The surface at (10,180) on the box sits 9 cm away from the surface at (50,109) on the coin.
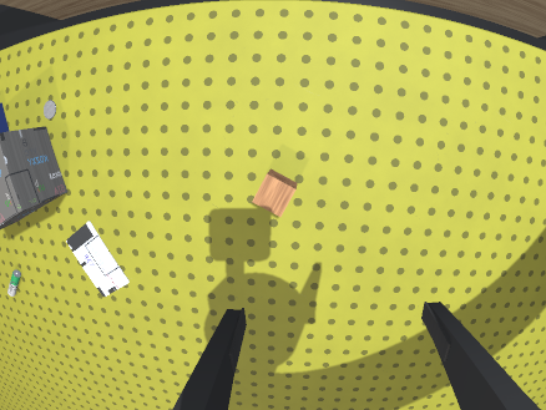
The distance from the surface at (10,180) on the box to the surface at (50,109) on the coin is 9 cm.
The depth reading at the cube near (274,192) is 24 cm.
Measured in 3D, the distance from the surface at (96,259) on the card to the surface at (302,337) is 23 cm.
